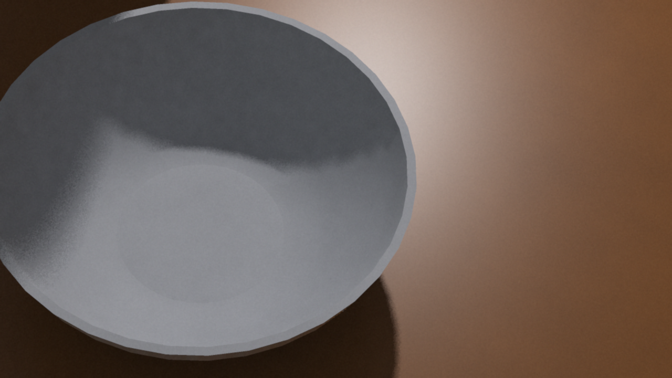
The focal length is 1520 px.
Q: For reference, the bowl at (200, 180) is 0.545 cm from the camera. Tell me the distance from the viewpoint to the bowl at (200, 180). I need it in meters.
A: About 0.545 meters, going by the photo. Is 0.545 cm a typo?
